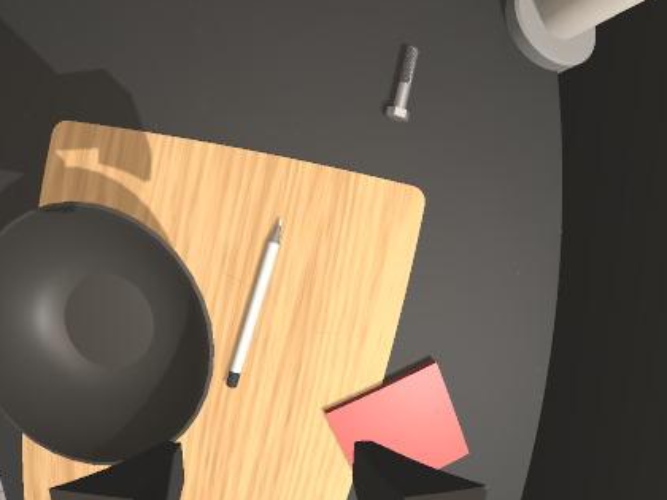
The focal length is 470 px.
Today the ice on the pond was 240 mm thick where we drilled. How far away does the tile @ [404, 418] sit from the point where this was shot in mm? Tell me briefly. Somewhere near 373 mm.
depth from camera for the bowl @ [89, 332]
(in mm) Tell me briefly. The depth is 339 mm.
